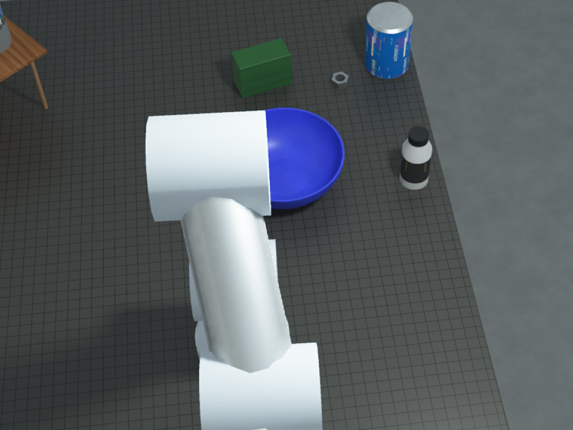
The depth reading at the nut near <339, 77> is 66.4 inches.
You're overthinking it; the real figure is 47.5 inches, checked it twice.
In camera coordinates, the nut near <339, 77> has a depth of 47.5 inches.
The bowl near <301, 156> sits 44.6 inches from the camera.
